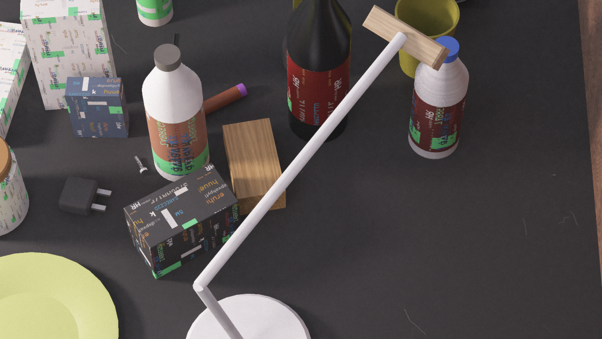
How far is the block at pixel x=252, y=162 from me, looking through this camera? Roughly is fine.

5 feet

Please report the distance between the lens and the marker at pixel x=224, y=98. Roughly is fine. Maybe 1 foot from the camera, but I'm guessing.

6 feet

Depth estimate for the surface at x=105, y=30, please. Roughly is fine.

5 feet

